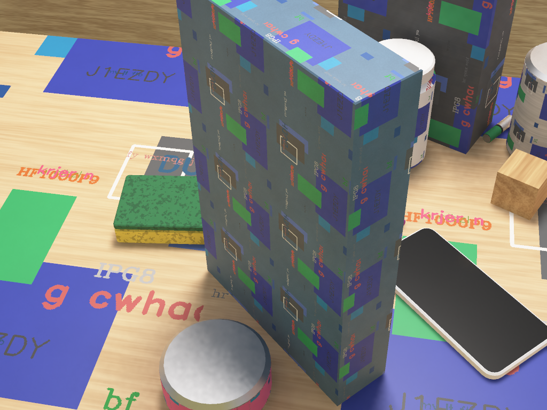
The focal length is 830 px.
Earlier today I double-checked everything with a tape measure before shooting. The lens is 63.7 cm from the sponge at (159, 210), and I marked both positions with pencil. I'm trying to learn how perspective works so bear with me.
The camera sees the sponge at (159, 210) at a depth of 63.7 cm.
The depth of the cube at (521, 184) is 63.4 cm.
